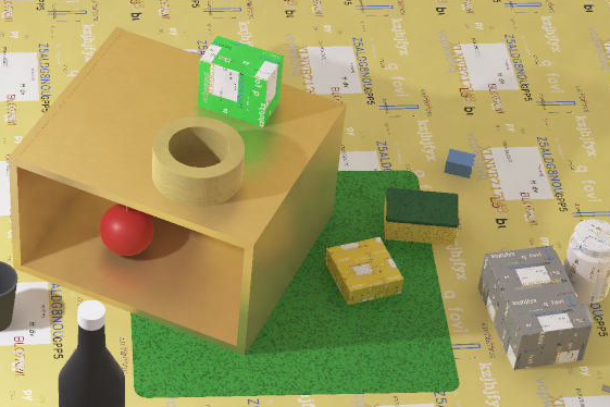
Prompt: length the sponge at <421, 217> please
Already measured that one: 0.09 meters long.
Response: 0.09 meters.

